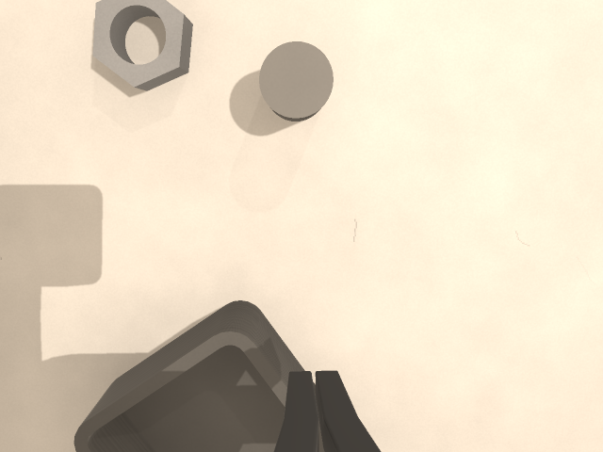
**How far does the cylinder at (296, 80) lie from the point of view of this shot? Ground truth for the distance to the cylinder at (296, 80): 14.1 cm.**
14.1 cm

